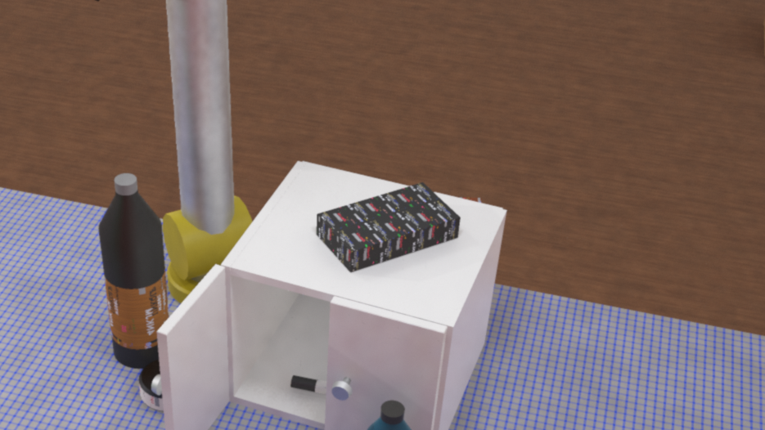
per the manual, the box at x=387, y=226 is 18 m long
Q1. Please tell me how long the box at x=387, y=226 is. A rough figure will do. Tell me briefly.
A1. 18 m can't be right. It looks like about 18 centimeters.

